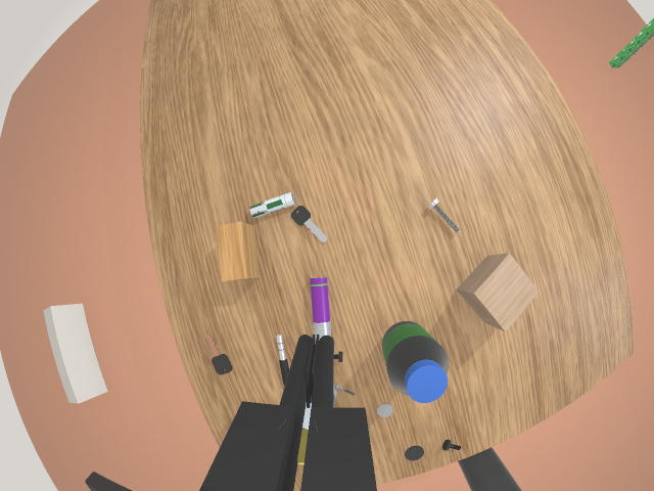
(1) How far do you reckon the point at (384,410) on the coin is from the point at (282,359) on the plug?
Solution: Approximately 13 centimeters
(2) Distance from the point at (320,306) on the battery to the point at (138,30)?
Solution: Approximately 289 centimeters
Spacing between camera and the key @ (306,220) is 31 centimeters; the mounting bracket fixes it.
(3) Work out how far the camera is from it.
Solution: 31 centimeters
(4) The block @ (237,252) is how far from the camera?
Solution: Approximately 28 centimeters
